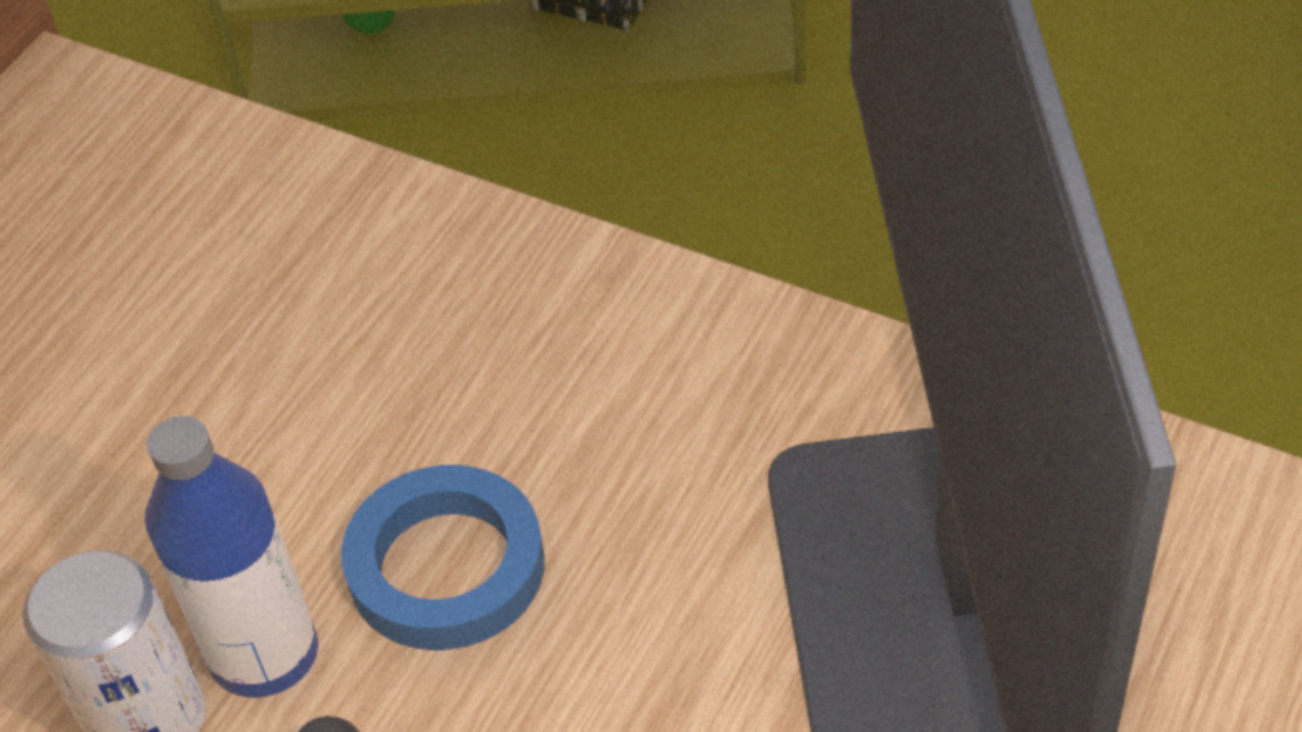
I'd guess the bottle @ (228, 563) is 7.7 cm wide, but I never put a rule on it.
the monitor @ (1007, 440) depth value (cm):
90.8
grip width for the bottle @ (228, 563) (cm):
6.1
